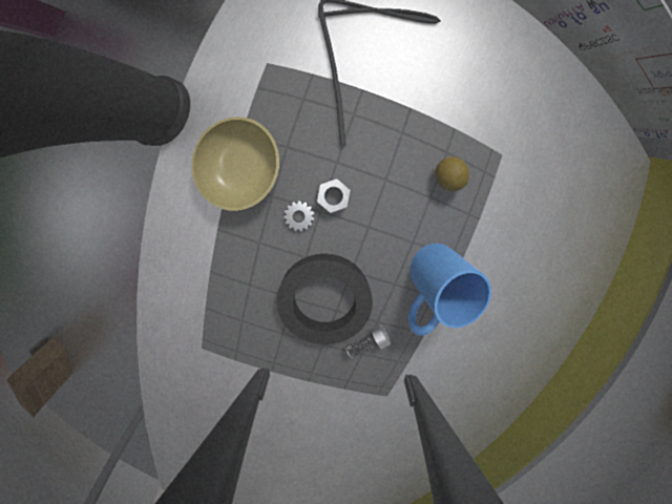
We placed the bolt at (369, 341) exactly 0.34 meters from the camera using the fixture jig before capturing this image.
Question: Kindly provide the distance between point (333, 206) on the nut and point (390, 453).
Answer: It comes to 0.534 meters.

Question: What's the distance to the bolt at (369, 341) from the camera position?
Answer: 0.34 meters.

